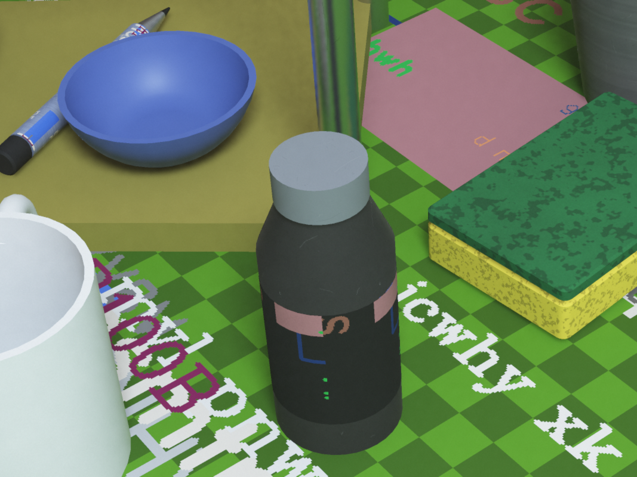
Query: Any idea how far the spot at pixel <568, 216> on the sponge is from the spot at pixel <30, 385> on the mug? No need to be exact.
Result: 0.21 meters
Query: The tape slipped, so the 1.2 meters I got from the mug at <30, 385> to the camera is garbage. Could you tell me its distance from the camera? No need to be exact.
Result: 0.45 meters
